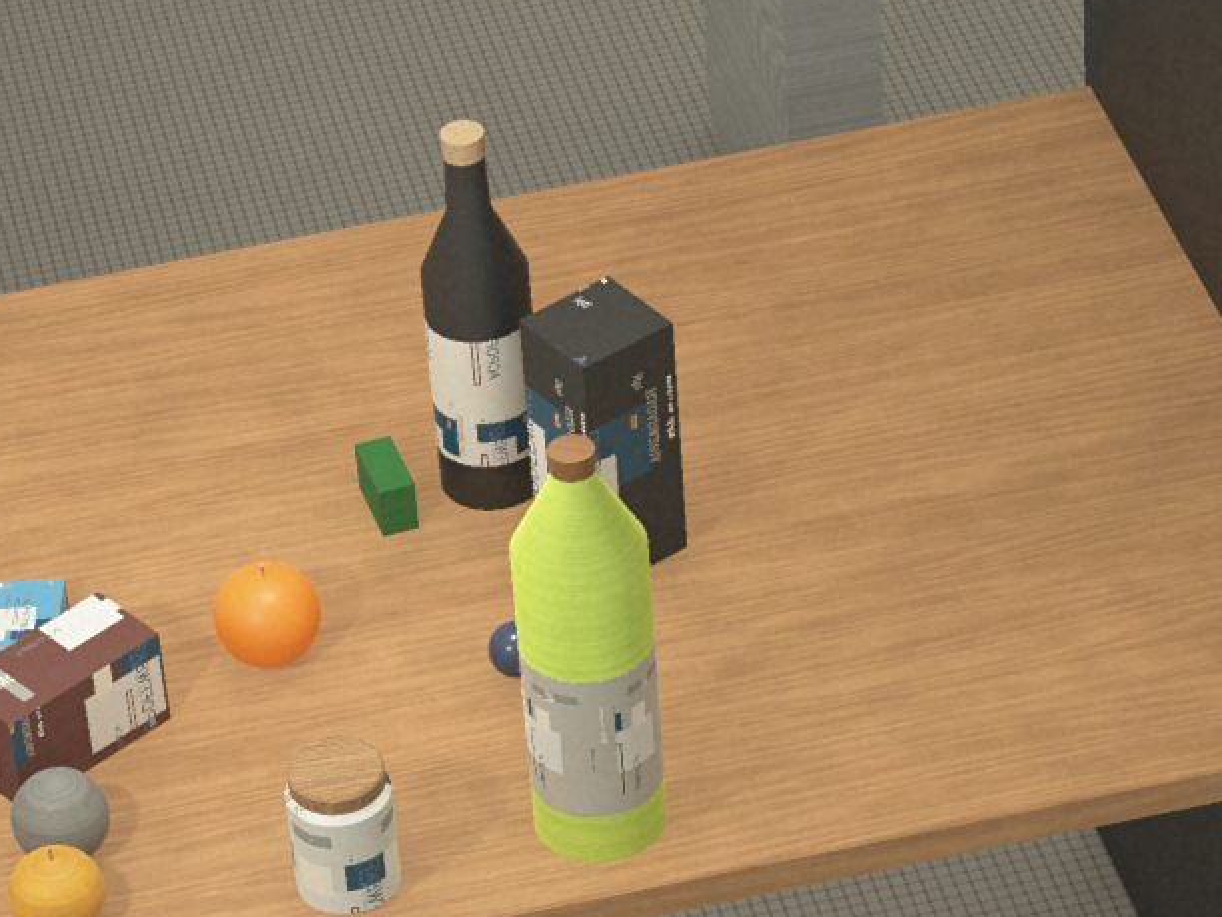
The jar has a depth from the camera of 348 centimeters.
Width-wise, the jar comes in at 7 centimeters.
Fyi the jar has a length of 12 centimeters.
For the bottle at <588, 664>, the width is 9 centimeters.
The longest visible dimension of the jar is 12 centimeters.
